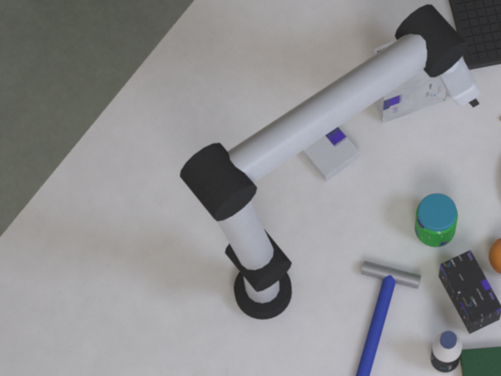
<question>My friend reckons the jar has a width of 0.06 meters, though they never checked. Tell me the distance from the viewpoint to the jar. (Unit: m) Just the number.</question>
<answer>3.2</answer>
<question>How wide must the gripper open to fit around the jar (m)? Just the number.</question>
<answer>0.08</answer>
